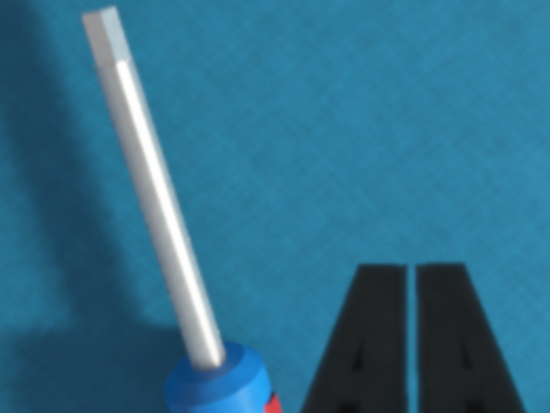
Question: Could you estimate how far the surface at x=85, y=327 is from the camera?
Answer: about 0.215 m

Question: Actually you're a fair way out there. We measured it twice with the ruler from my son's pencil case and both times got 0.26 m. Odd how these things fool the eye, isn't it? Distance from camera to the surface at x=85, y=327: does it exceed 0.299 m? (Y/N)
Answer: N

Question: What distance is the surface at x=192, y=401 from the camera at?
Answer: about 0.235 m

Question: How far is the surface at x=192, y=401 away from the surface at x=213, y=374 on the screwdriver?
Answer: about 0.008 m

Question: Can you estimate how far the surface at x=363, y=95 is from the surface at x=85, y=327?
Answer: about 0.097 m

